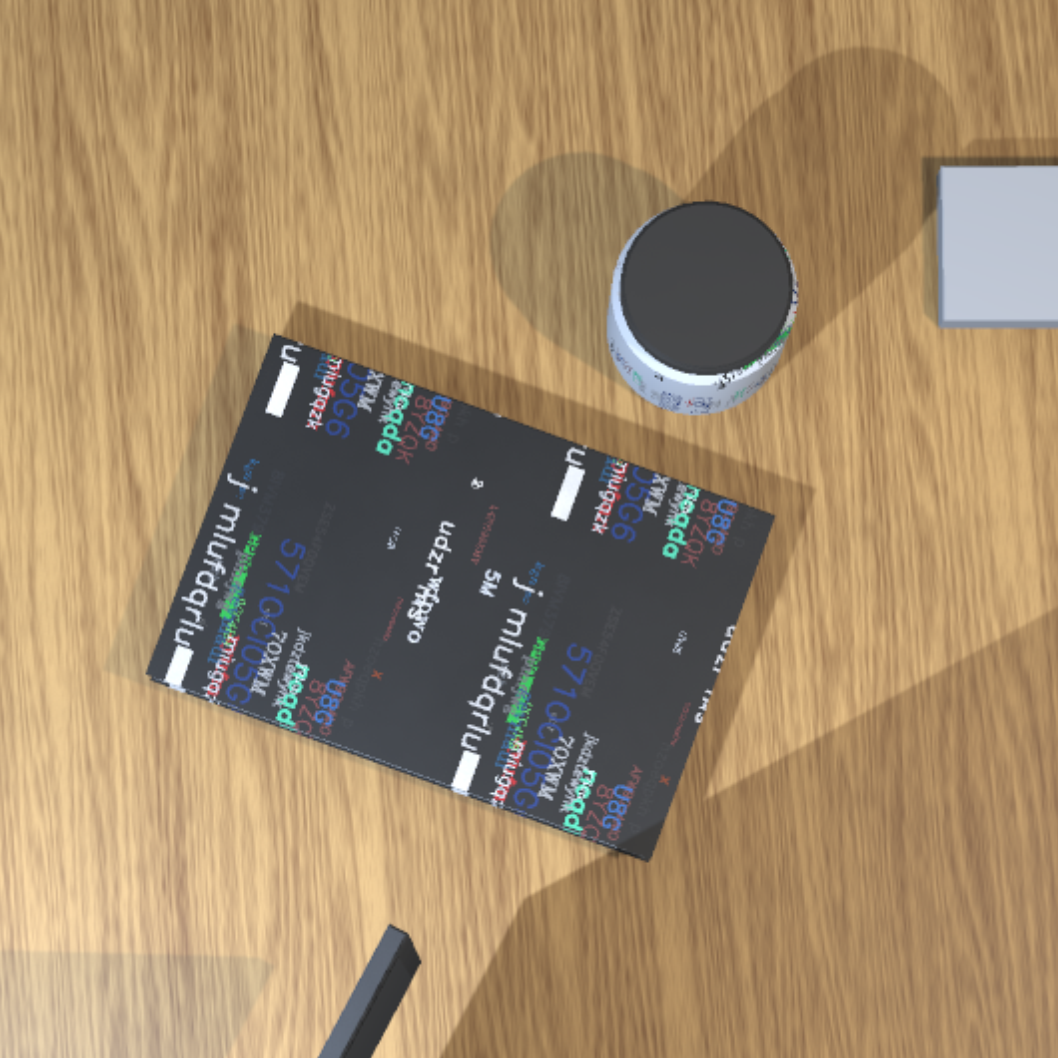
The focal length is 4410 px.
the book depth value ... 2.03 metres.
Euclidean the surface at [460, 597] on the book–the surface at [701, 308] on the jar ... 0.18 metres.
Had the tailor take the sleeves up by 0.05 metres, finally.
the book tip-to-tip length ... 0.25 metres.
